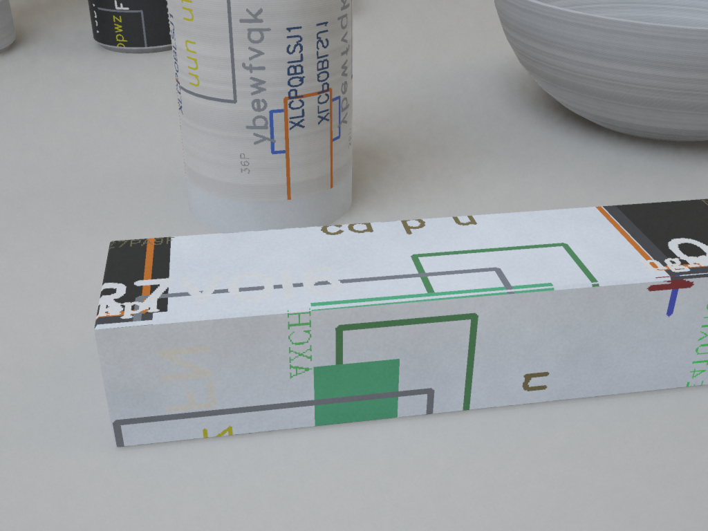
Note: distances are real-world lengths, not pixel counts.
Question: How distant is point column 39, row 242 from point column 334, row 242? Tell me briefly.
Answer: 13.6cm

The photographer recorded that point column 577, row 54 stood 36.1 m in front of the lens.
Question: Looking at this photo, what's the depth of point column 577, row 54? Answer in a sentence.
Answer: 36.1 m can't be right. It looks like about 36.1cm.

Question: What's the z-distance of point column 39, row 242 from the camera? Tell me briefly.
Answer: Depth: 31cm.

